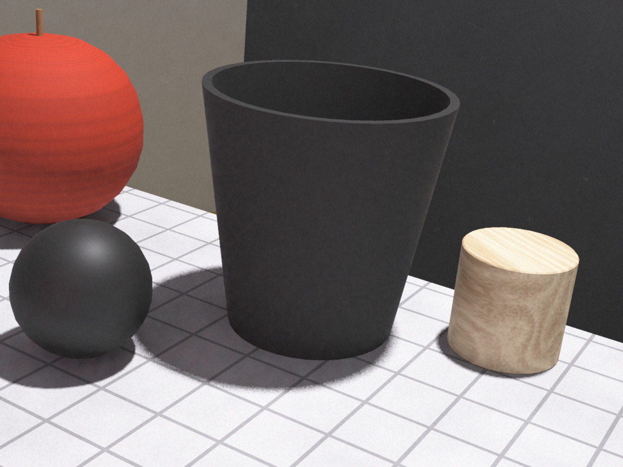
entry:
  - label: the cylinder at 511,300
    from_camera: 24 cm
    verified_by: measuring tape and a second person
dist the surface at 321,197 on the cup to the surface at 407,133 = 2.5 cm
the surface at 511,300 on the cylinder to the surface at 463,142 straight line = 30.4 cm
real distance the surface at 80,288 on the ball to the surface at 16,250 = 8.7 cm
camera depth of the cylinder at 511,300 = 24 cm
